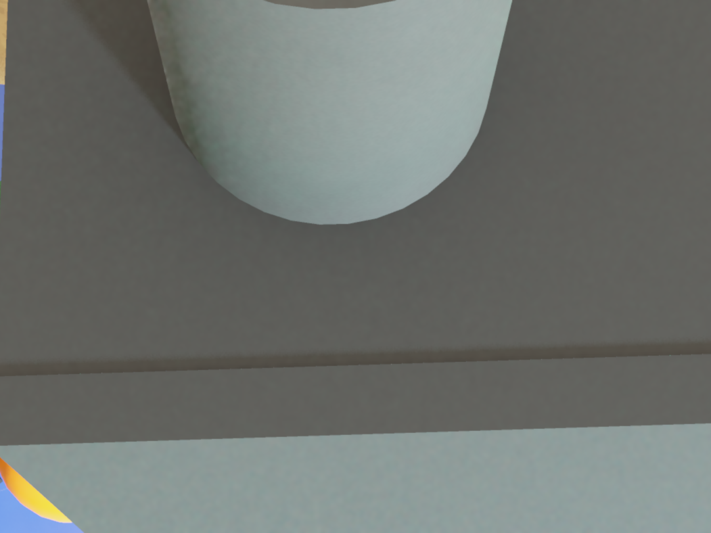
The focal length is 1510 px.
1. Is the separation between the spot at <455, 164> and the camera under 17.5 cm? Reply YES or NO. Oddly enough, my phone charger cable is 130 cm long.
NO.
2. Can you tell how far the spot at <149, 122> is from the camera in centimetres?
29.1 cm.
